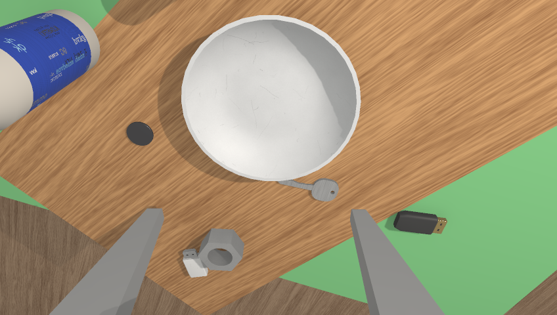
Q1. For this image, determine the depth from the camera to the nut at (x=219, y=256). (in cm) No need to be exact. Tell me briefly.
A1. 38 cm from the camera.

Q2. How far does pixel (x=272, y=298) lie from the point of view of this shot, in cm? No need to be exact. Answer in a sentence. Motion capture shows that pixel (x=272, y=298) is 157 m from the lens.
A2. Roughly 157 cm. The 157 m figure must have the wrong number or unit.

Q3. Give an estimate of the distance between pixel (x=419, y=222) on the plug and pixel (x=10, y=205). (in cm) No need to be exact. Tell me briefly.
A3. 148 cm

